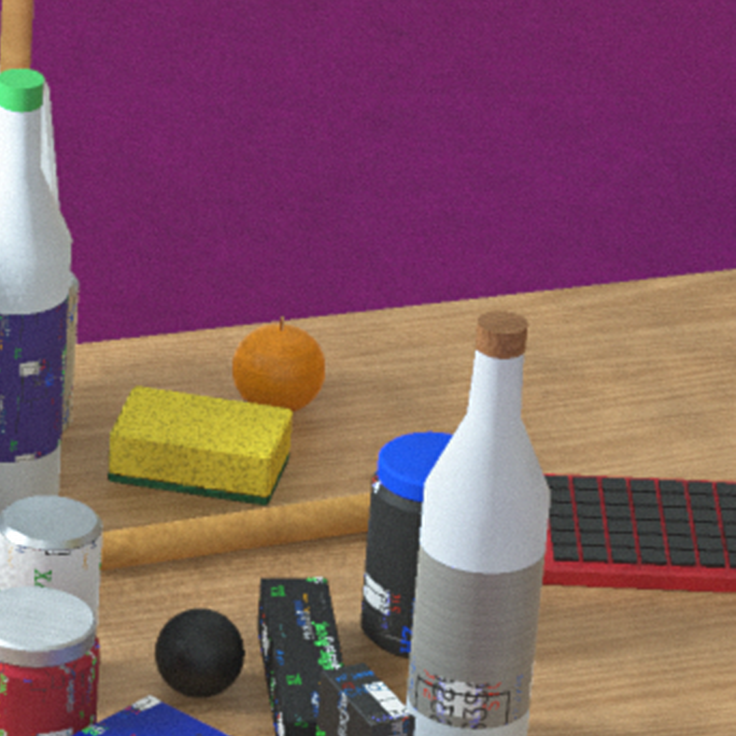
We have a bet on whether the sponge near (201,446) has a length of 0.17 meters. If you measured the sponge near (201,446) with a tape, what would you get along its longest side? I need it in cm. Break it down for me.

Distance from the camera ≈ 412.9 cm
Opposite edges: (110, 431), (287, 459)
Apparent size = √((287 - 110)² + (459 - 431)²) = 179 px
Focal length ≈ 6220 px
Real size = distance from the camera · apparent size / focal length = 412.9 · 179 / 6220 = 11.9 cm
